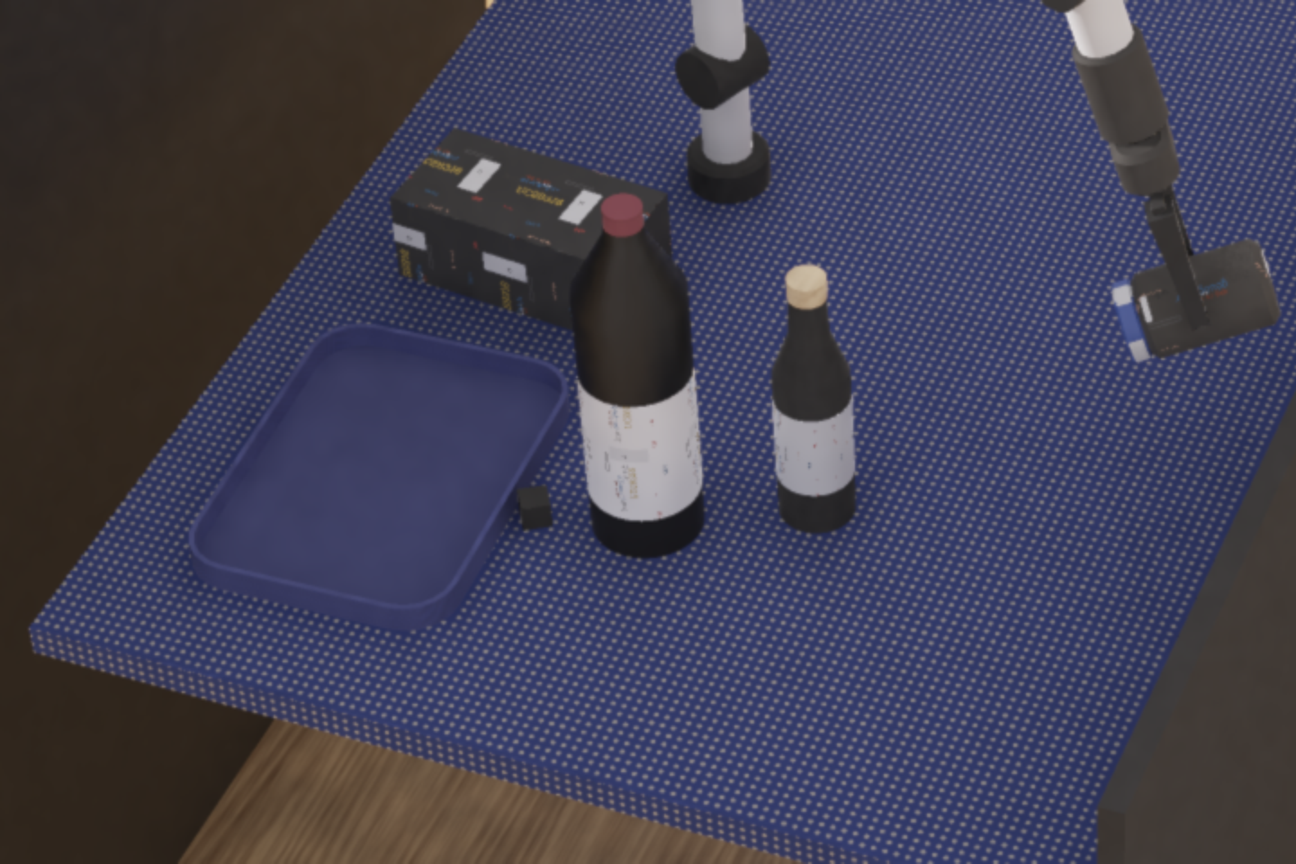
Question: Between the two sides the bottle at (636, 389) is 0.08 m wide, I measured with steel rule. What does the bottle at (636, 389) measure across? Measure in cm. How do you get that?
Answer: Physical size: about 8.0 cm (given)
So the width is 8.0 cm.
